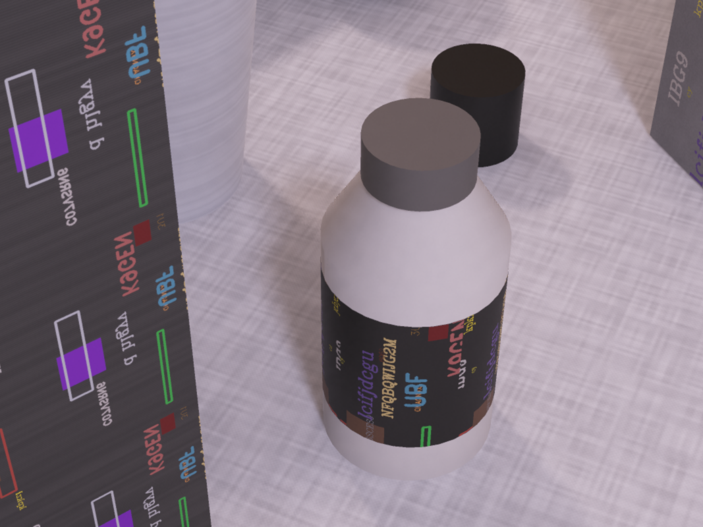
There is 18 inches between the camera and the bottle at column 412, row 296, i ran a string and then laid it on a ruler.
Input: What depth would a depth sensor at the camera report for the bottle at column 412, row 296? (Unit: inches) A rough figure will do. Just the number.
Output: 18
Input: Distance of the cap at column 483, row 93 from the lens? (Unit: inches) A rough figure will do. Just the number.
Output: 25
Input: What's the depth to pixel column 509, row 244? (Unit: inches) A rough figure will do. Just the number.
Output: 19
